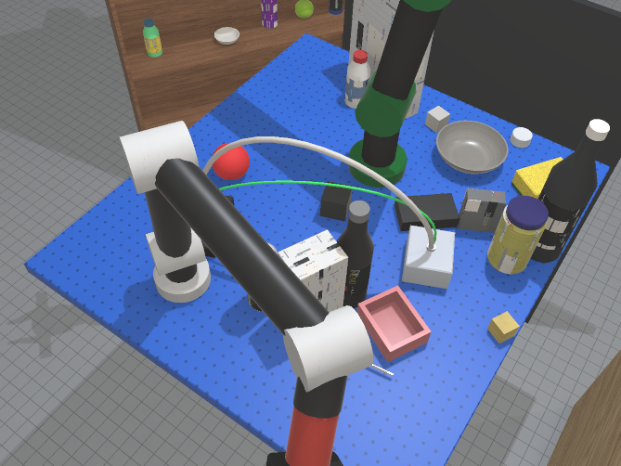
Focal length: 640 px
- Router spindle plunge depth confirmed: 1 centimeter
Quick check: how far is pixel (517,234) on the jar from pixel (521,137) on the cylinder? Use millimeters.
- 356 millimetres
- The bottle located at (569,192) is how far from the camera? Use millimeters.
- 1016 millimetres
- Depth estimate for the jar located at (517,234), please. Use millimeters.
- 1054 millimetres
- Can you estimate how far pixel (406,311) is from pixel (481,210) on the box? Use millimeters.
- 243 millimetres
